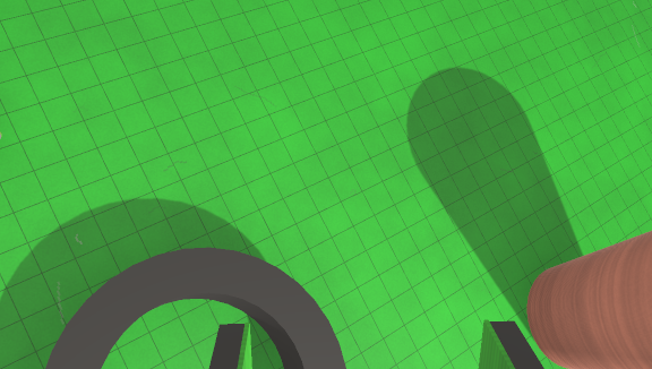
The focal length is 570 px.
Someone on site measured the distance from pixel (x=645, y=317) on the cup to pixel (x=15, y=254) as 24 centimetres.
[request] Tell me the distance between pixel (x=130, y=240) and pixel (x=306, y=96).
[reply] Taking depth into account, pixel (x=130, y=240) and pixel (x=306, y=96) are 10.7 centimetres apart.
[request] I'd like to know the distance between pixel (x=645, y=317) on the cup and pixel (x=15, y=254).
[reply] As the crow flies, pixel (x=645, y=317) on the cup to pixel (x=15, y=254) is 24 centimetres.
